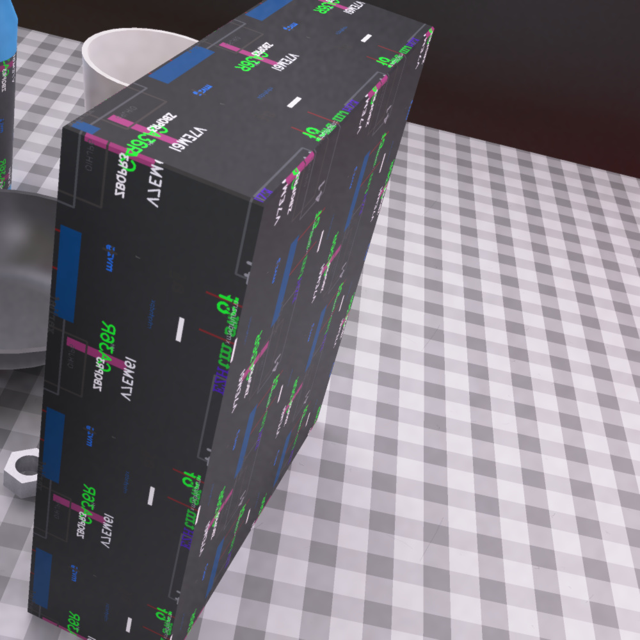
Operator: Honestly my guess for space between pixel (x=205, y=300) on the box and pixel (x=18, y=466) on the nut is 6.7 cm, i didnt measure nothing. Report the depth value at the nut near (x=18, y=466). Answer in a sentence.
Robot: Seen from the camera, the nut near (x=18, y=466) lies at a depth of 44.8 cm.
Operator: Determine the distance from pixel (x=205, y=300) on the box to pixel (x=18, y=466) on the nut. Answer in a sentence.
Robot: A straight line from pixel (x=205, y=300) on the box to pixel (x=18, y=466) on the nut would be 20.8 cm long.
